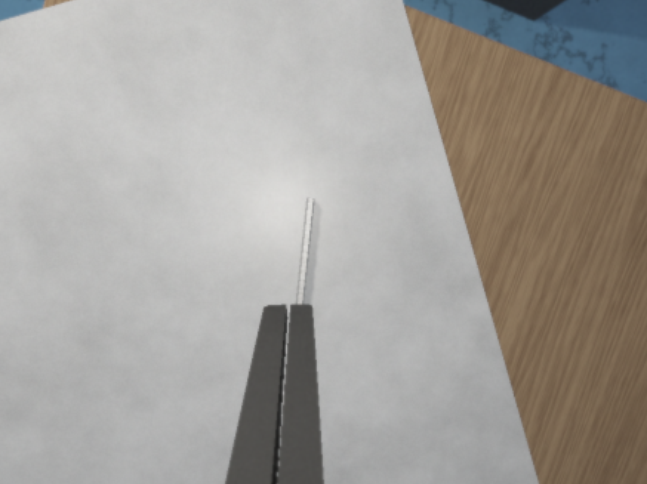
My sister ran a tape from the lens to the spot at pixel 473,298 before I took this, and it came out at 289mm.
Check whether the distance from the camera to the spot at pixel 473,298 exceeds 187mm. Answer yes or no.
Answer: Yes.
